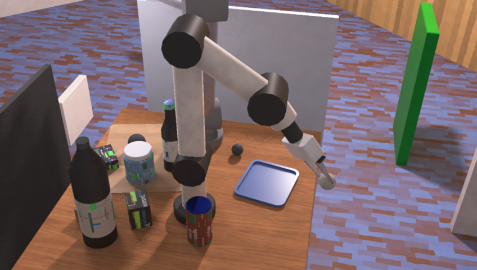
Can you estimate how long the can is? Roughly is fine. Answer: It's about 13 cm long.
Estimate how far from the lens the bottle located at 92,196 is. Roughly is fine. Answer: 126 cm or so.
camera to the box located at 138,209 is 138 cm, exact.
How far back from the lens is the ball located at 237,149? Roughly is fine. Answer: The depth is 166 cm.
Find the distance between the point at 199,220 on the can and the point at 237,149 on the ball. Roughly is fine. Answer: It comes to 39 cm.
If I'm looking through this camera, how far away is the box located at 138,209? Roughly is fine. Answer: 138 cm, as you mentioned.
